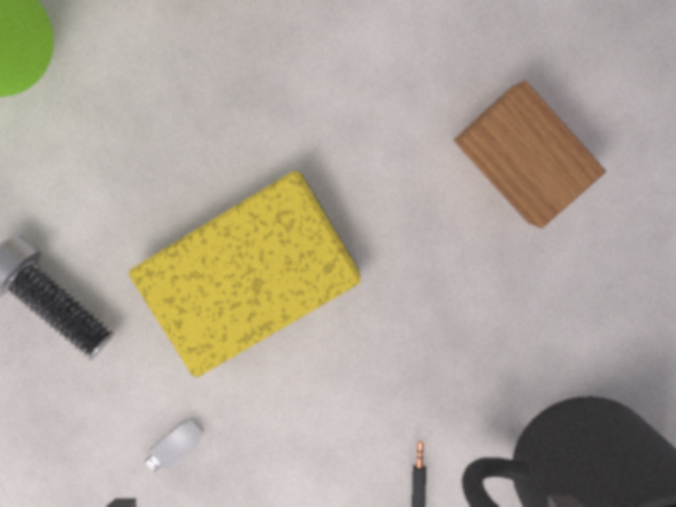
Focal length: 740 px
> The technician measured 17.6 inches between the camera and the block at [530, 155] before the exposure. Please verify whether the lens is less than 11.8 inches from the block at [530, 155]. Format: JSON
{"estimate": false}
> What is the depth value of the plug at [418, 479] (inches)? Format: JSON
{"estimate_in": 20}
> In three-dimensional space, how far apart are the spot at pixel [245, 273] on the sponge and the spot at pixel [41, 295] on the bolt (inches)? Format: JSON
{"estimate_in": 5.3}
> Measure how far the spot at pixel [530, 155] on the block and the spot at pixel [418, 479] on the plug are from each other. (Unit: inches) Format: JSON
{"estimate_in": 9.1}
